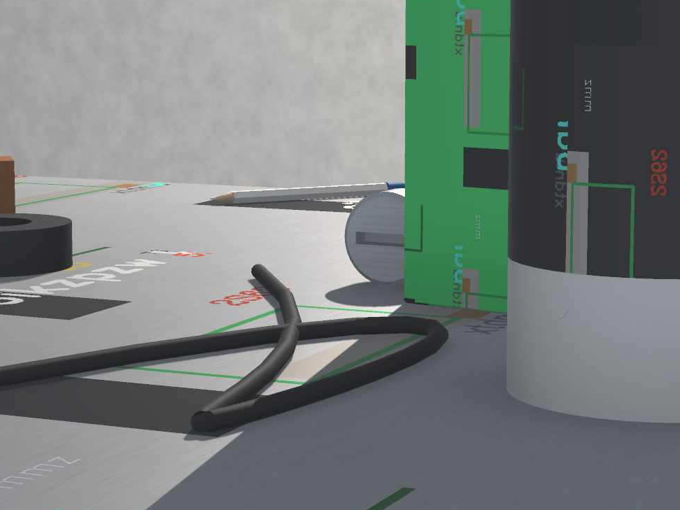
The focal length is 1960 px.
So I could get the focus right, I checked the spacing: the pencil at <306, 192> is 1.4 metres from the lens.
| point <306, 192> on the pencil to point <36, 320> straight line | 0.518 metres |
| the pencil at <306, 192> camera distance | 1.4 metres |
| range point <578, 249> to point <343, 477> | 0.136 metres |
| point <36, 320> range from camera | 0.9 metres |
